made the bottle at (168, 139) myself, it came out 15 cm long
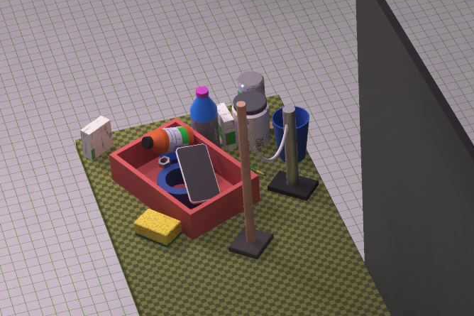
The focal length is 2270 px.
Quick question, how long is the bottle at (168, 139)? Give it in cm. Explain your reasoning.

Actual size = 15.0 cm (as stated)
Answer: 15.0 cm
